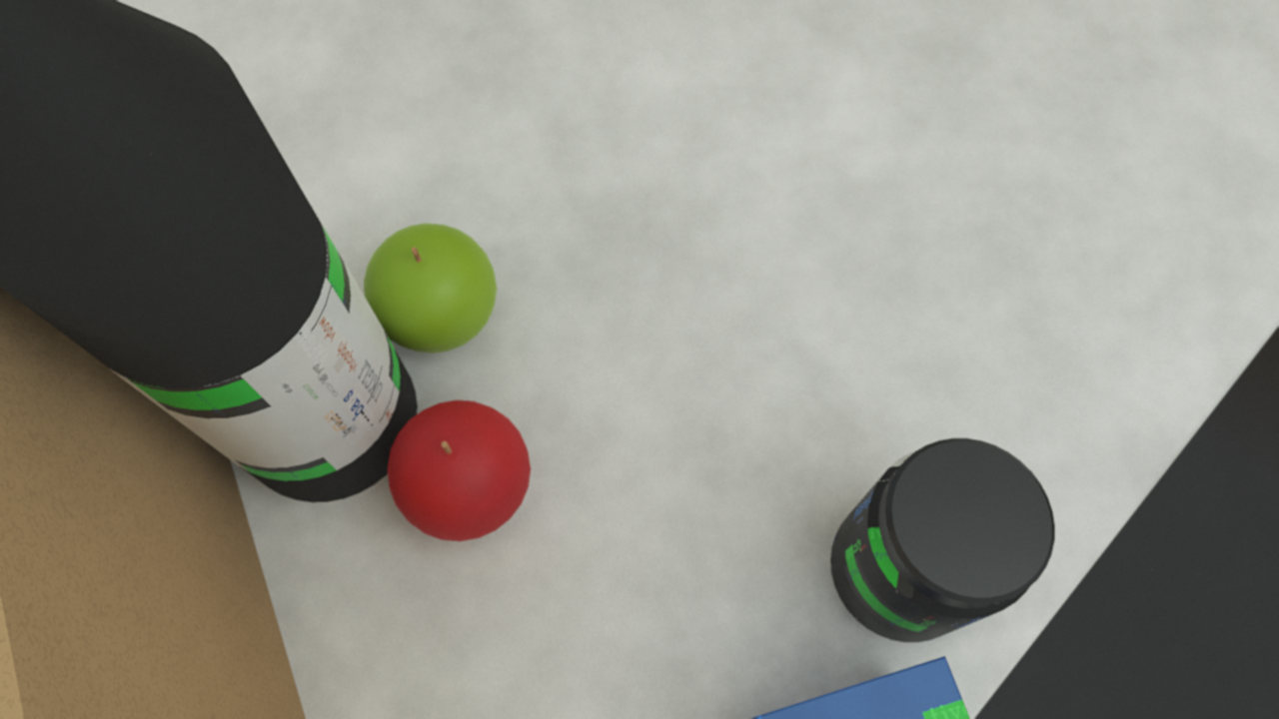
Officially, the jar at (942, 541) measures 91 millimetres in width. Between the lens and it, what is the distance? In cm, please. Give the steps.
Physical span = 9.1 cm (your figure)
Endpoints: (904, 455), (975, 621)
Span in pixels = √((975 − 904)² + (621 − 455)²) = 181 px
Focal length ≈ 990 px
Depth = focal length × physical span / span in pixels = 990 × 9.1 / 181 = 49.8 cm
